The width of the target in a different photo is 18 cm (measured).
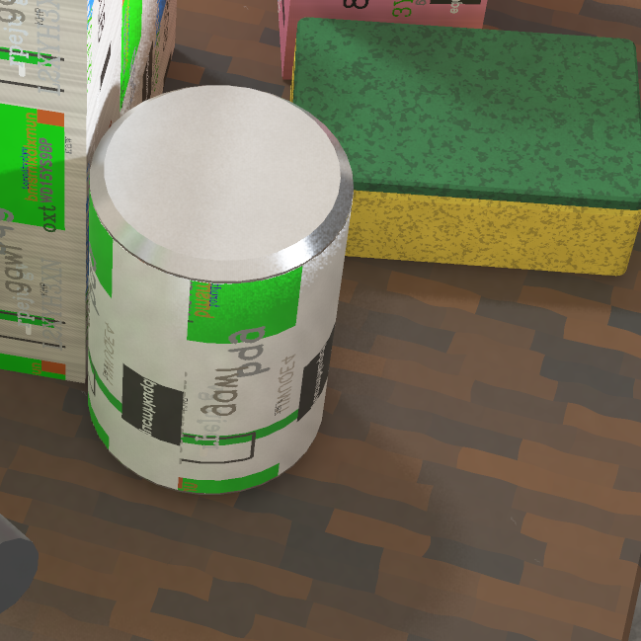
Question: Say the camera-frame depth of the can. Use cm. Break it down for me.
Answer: Actual size ~ 7.1 cm
Edge pixels: (89, 288), (339, 290)
Size in pixels = sqrt((339 - 89)**2 + (290 - 288)**2) = 250 px
Focal length ~ 2310 px
Depth = focal length * actual size / size in pixels = 2310 * 7.1 / 250 = 65.6 cm
